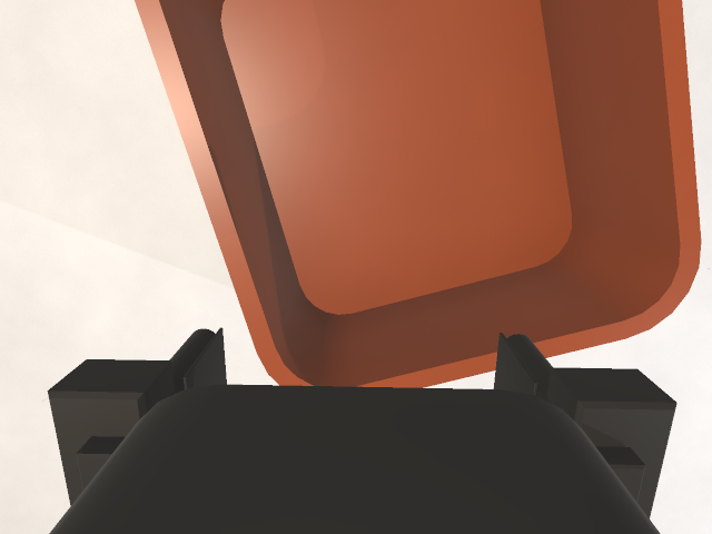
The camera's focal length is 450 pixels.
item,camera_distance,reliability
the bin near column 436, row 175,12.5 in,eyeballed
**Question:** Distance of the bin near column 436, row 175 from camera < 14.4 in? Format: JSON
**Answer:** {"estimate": true}

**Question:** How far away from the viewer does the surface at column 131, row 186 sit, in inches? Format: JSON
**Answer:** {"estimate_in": 9.8}

